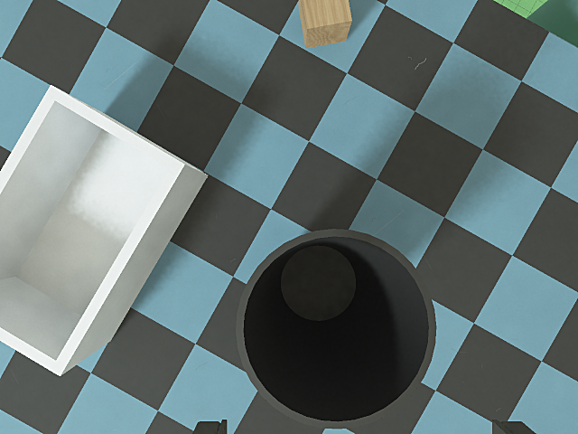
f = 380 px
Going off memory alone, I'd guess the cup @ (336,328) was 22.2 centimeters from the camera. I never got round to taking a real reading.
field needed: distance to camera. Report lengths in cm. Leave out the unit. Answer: 23.4
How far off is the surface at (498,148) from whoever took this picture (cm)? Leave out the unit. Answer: 25.3
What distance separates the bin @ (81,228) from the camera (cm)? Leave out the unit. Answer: 25.2
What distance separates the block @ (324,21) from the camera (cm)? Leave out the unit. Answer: 22.6
